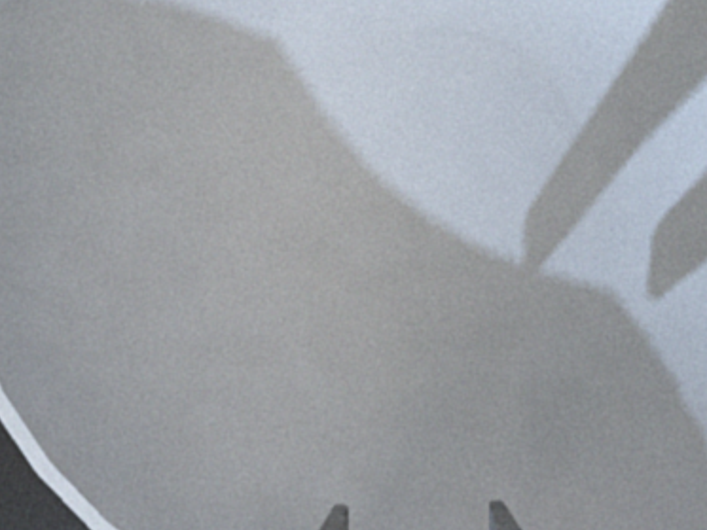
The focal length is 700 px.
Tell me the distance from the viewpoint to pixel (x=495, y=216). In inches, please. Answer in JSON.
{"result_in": 6.3}
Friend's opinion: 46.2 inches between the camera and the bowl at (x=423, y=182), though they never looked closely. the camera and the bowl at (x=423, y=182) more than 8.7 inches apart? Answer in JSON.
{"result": false}
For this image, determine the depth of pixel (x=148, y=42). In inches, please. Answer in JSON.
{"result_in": 5.8}
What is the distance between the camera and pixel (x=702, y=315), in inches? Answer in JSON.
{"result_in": 5.8}
